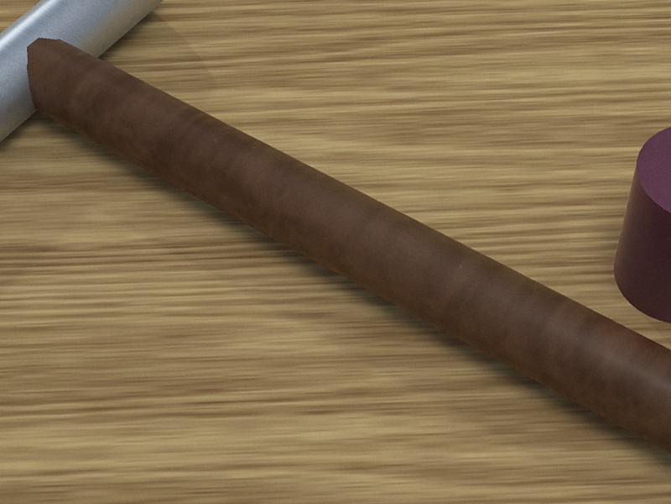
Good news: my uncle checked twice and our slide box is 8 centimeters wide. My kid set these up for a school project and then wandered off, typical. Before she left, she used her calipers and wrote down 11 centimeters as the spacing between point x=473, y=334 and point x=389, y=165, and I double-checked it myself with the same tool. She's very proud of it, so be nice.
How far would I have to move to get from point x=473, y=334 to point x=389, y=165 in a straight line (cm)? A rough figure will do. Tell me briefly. From what you told me, 11 centimeters.
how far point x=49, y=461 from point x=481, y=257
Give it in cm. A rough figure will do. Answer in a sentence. It comes to 18 centimeters.
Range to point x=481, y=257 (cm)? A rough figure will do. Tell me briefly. 52 centimeters.
